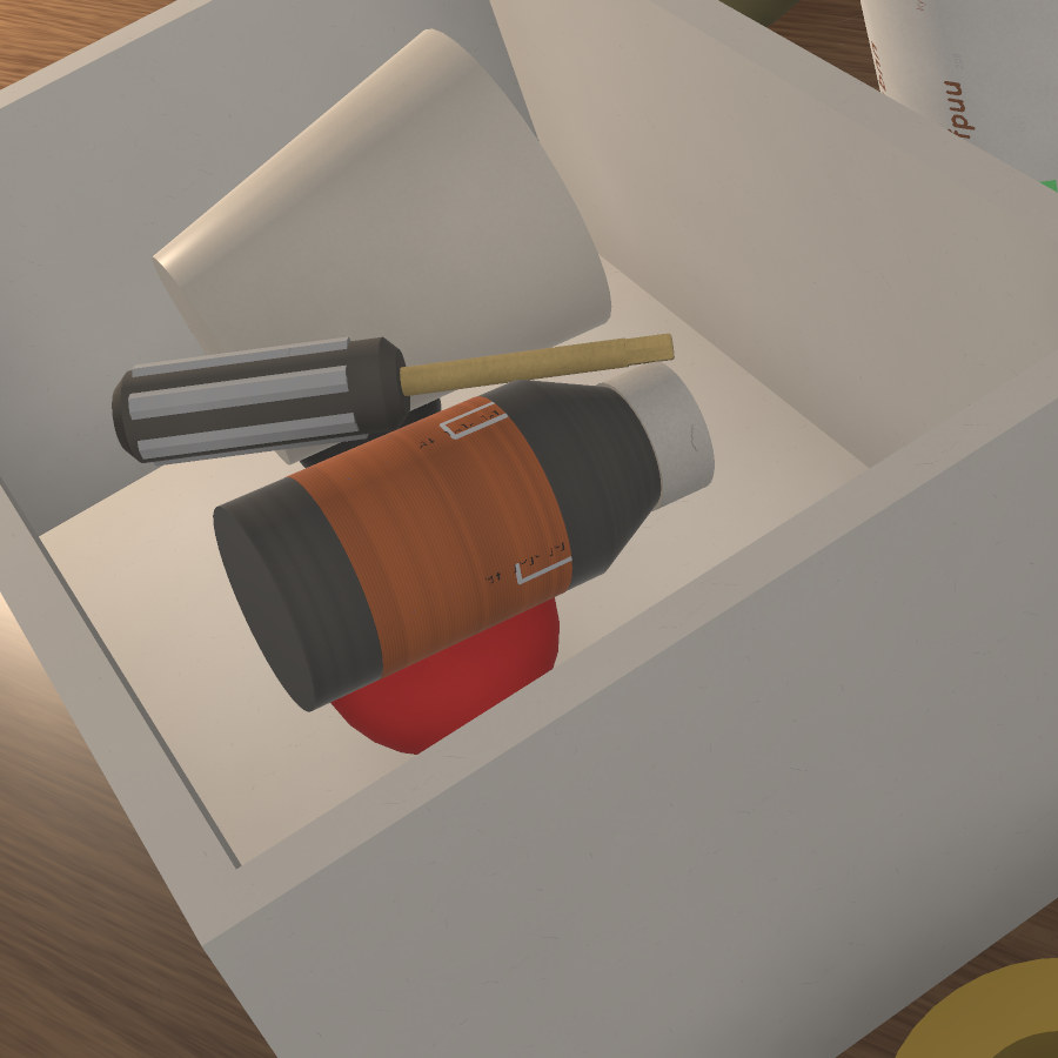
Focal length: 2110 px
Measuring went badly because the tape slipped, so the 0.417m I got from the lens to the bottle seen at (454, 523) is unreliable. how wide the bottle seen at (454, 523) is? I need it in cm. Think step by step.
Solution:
Depth ≈ 42.9 cm
Edge pixels: (427, 417), (518, 612)
Apparent size = √((518 − 427)² + (612 − 417)²) = 215 px
Physical size = depth × apparent size ÷ focal length = 42.9 × 215 ÷ 2110 = 4.4 cm
